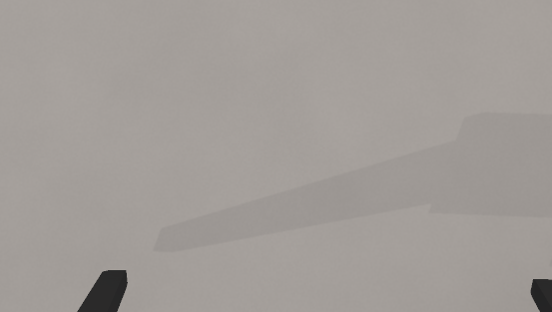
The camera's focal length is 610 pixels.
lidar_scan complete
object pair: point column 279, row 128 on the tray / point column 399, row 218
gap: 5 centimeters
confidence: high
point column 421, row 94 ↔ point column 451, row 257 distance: 6 centimeters.
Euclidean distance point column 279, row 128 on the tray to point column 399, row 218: 5 centimeters.
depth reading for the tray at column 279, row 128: 21 centimeters.
